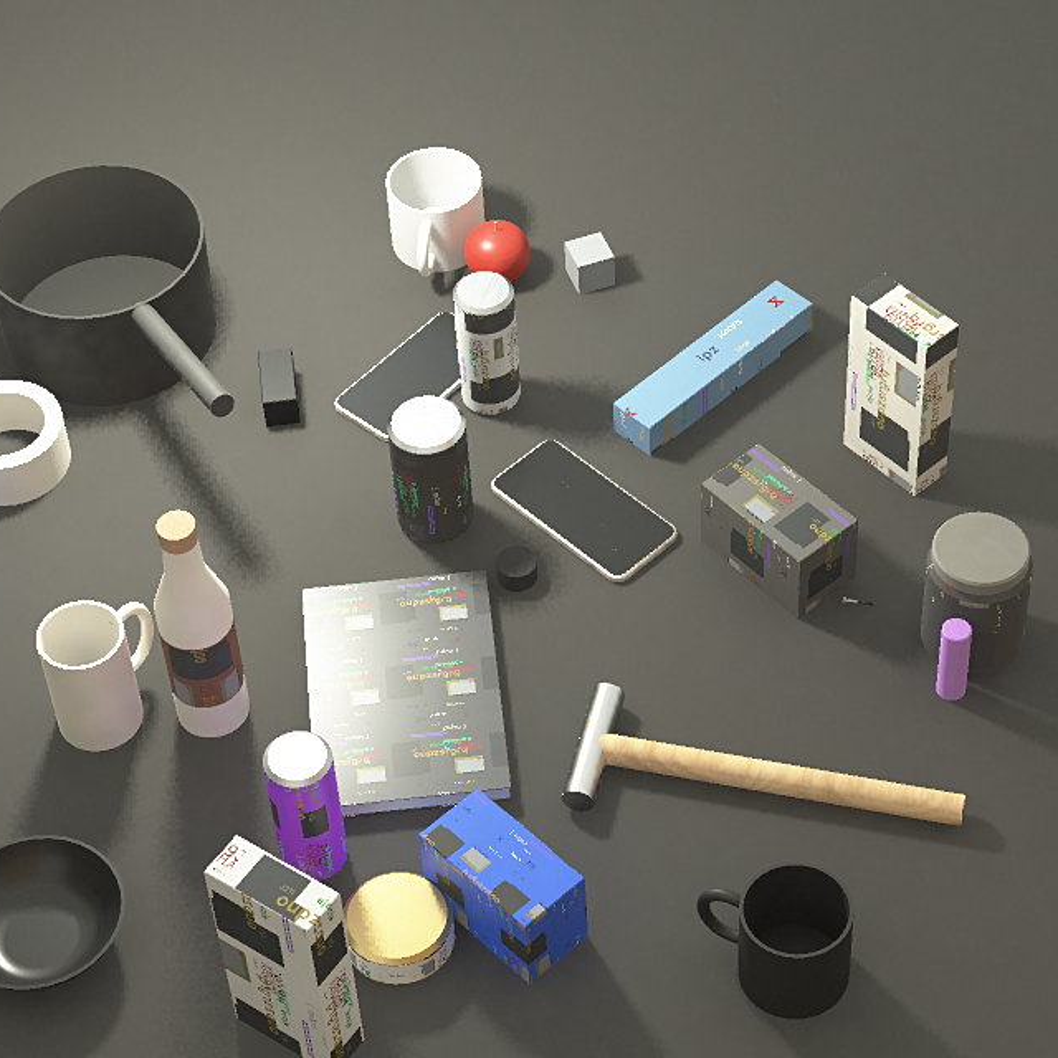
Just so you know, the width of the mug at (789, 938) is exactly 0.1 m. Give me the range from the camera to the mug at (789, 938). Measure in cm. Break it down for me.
True size ≈ 10.0 cm (your figure)
Edge pixels: (738, 961), (852, 919)
Size in pixels = √((852 - 738)² + (961 - 919)²) = 121 px
Focal length ≈ 2990 px
Distance from the camera = focal length · true size / size in pixels = 2990 · 10.0 / 121 = 247.1 cm
